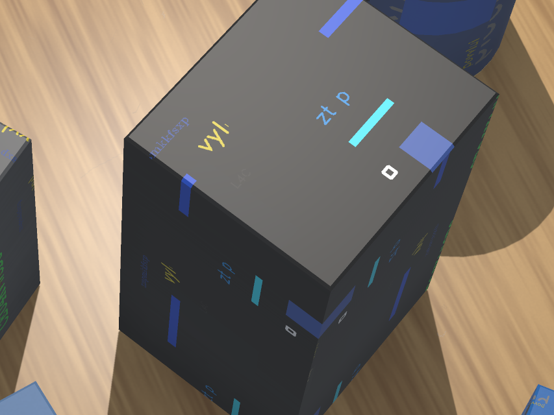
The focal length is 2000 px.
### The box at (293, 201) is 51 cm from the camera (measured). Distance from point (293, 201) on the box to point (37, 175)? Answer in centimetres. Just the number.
16.4

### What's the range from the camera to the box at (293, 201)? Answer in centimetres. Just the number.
51

